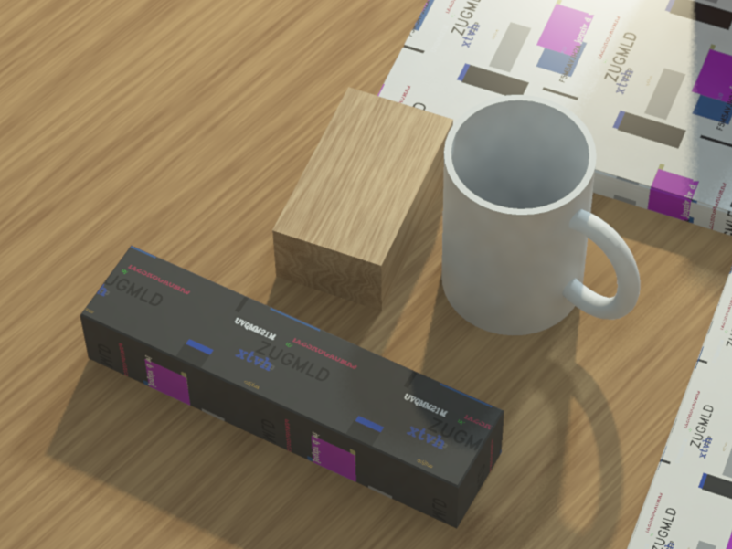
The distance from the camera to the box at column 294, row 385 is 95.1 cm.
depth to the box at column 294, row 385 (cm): 95.1
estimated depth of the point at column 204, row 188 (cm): 105.1
